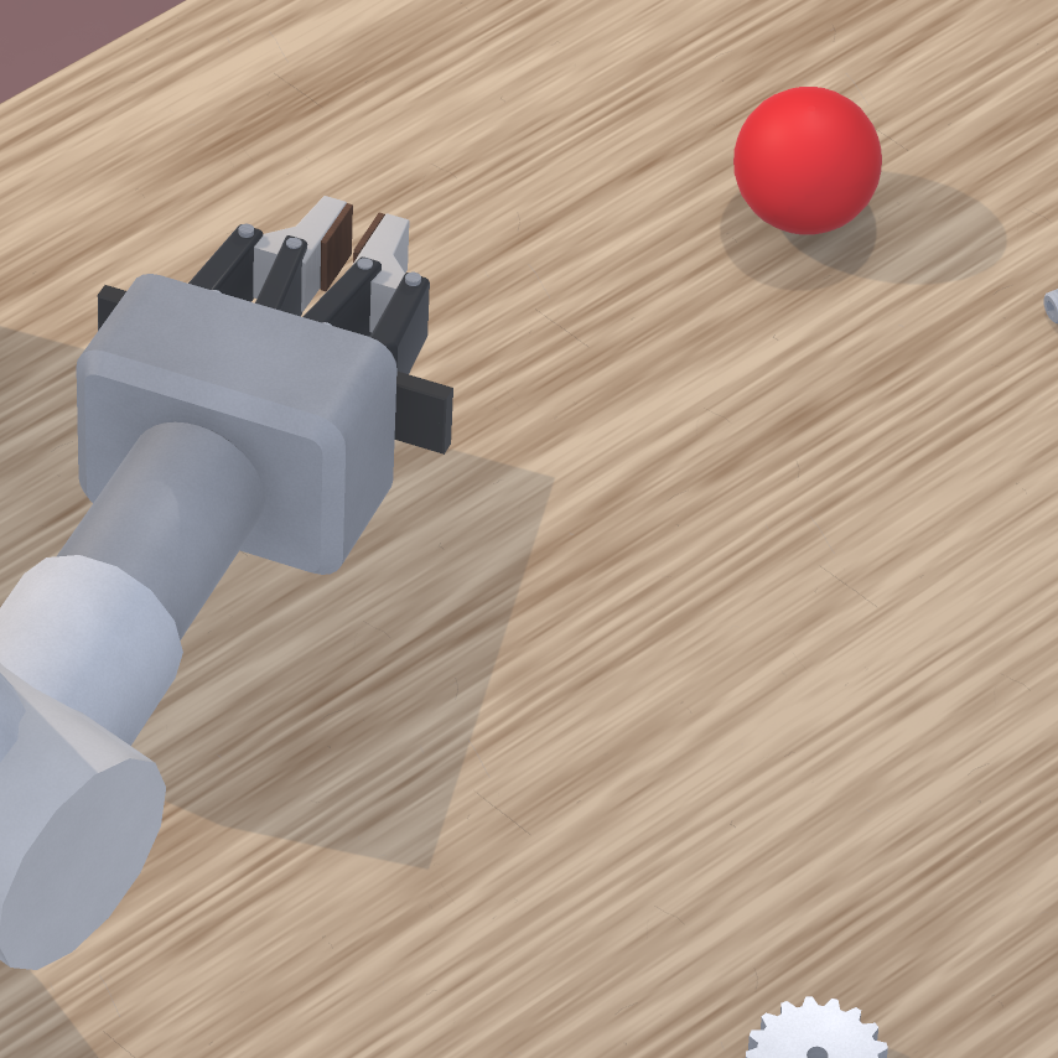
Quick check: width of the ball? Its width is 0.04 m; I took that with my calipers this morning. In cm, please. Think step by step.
True size ≈ 4.0 cm (given)
No estimate is needed, so the answer is 4.0 cm.
